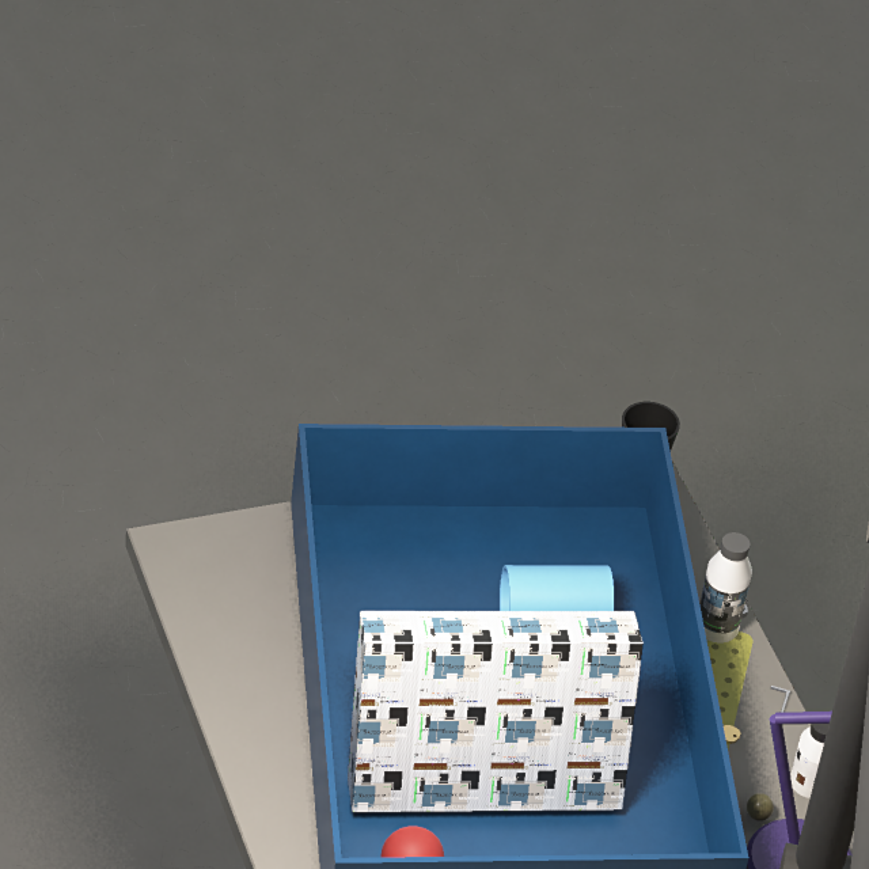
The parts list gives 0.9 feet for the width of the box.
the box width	0.9 feet
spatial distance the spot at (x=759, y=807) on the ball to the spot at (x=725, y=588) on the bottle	0.8 feet
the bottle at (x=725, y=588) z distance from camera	11.7 feet
